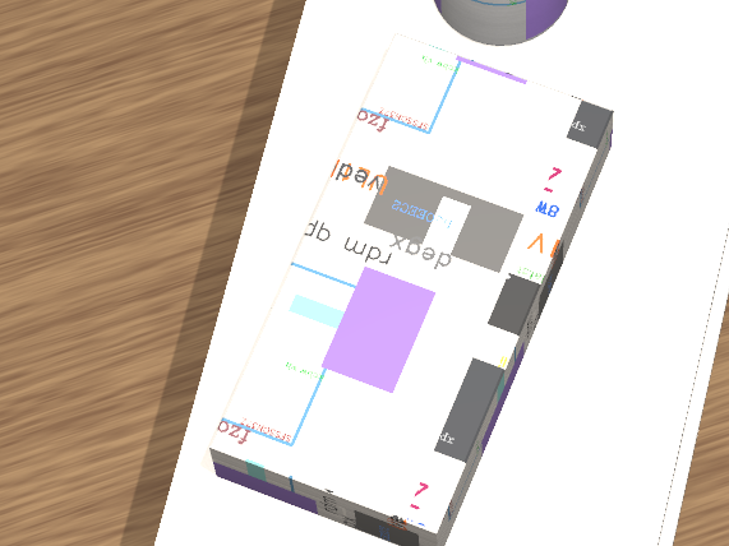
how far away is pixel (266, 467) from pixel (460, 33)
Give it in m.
A string stretched from pixel (460, 33) to pixel (266, 467) would measure 0.19m.
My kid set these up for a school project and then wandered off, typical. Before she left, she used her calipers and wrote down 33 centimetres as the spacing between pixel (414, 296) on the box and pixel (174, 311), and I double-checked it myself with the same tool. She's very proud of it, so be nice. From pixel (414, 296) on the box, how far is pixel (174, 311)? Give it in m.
The vector from pixel (414, 296) on the box to pixel (174, 311) has a length of 0.33m.
